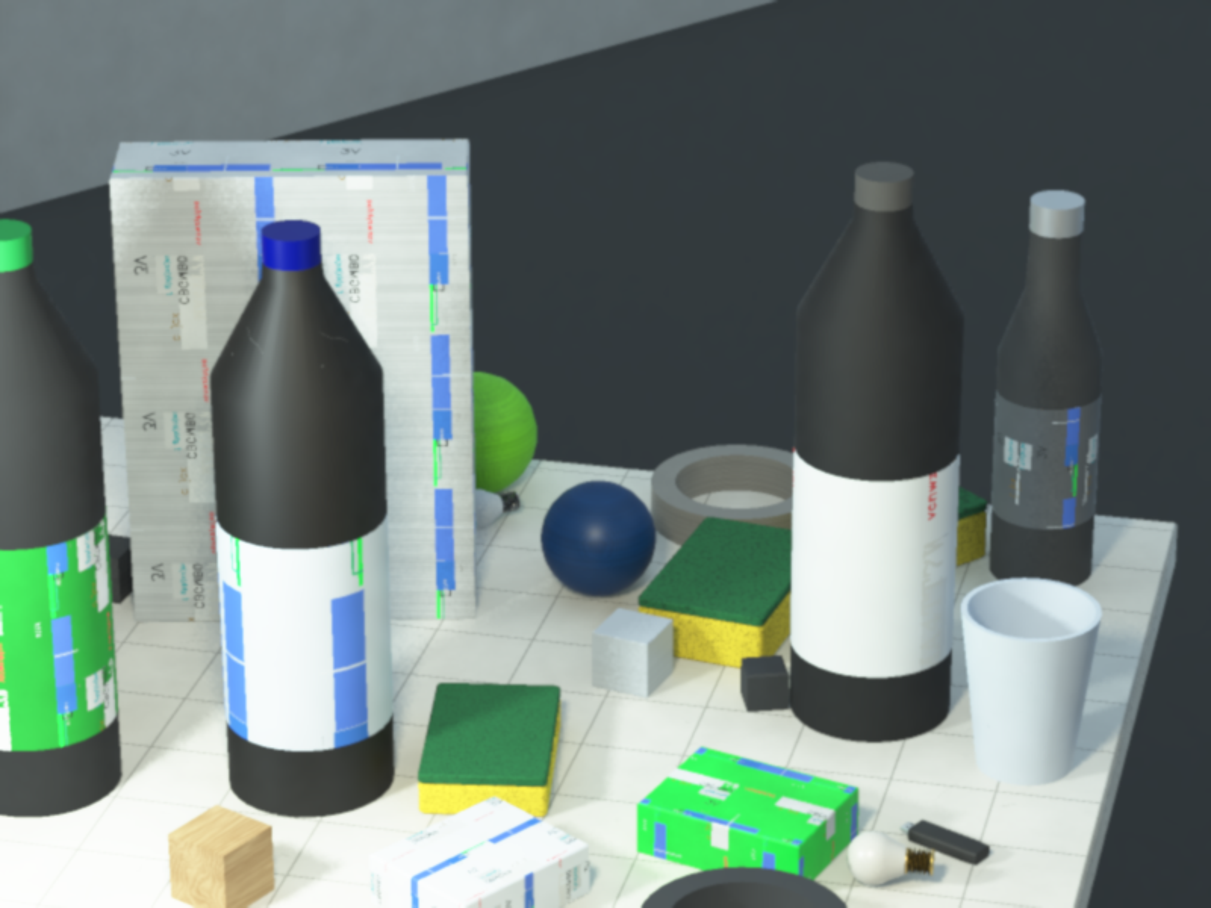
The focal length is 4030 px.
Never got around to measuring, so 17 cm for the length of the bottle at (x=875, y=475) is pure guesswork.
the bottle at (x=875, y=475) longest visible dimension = 32 cm
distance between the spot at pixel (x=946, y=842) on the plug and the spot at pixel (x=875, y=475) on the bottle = 20 cm
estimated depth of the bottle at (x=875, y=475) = 210 cm
